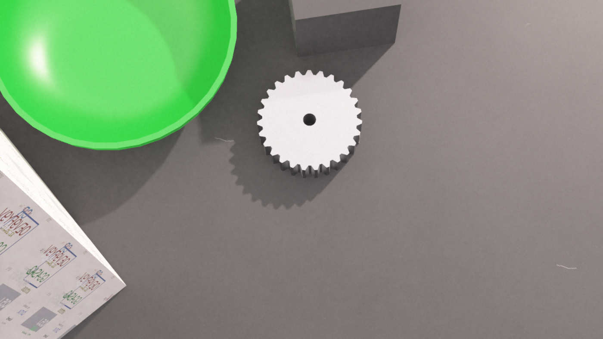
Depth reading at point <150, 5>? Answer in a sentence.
I'd estimate 61.2 cm.
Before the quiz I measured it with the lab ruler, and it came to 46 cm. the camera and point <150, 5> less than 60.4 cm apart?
Yes
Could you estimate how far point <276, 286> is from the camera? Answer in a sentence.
The camera is 43.3 cm from point <276, 286>.
